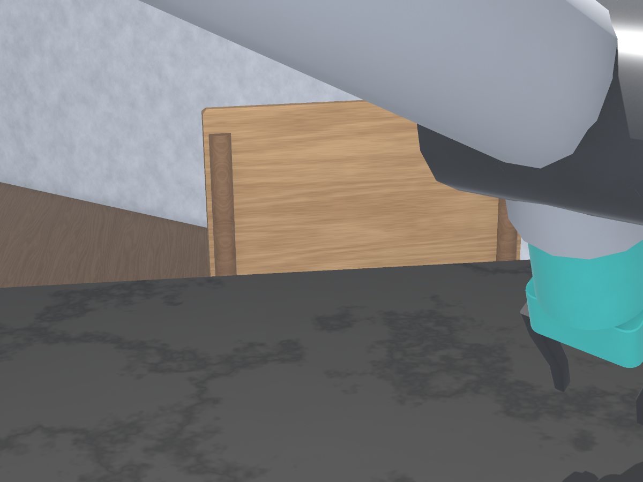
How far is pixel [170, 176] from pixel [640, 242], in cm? Taking depth into account, pixel [170, 176] and pixel [640, 242] are 319 cm apart.
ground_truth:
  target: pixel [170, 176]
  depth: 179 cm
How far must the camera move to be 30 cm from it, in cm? That comes to 149 cm.
